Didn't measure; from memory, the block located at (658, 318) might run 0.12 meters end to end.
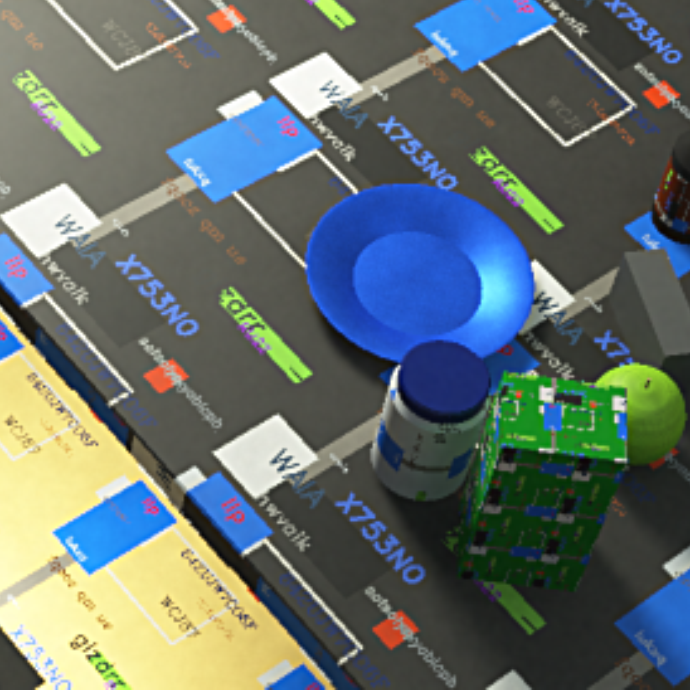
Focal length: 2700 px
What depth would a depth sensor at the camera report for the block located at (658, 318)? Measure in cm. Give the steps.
True span ≈ 12.3 cm
Edges: (627, 252), (685, 394)
Span in the image = √((685 − 627)² + (394 − 252)²) = 153 px
Distance = focal length × true span ÷ span in the image = 2700 × 12.3 ÷ 153 = 217.1 cm
